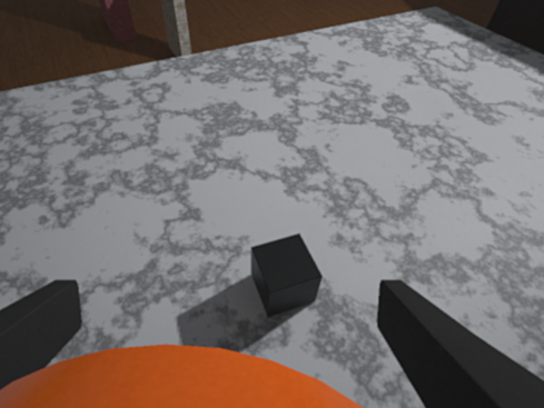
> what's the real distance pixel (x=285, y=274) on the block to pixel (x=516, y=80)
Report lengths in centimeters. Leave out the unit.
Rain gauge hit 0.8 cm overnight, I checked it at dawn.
30.7
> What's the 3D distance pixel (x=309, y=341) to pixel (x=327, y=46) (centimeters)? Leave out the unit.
29.7
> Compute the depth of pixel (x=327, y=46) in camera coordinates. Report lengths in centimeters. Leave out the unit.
34.7
